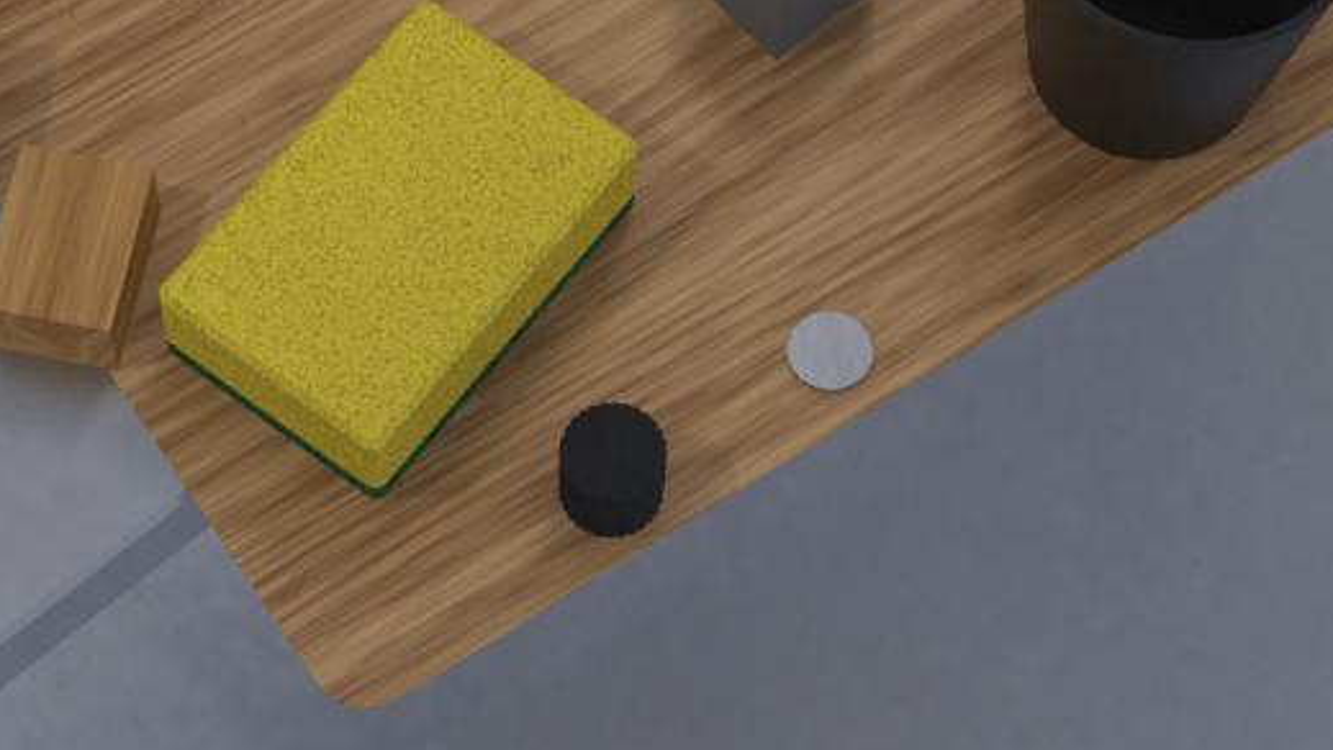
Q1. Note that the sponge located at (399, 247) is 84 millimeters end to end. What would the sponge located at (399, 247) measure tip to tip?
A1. 84 millimeters.

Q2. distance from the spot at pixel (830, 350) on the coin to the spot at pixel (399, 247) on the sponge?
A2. I get 86 millimeters.

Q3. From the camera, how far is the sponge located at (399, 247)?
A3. The depth is 749 millimeters.

